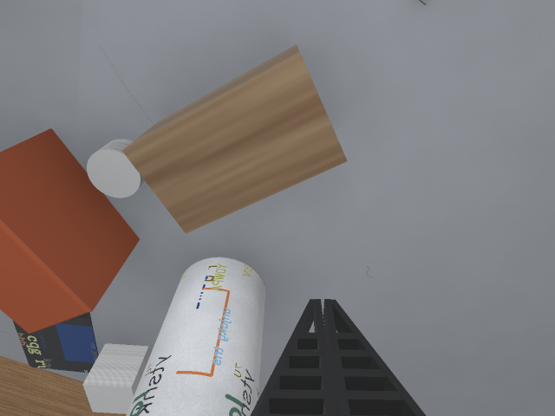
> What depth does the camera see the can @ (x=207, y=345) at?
Around 14.3cm.
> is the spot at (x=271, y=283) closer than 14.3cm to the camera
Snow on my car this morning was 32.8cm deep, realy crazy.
No
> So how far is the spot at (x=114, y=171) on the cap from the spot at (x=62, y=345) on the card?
That's roughly 16.4cm.
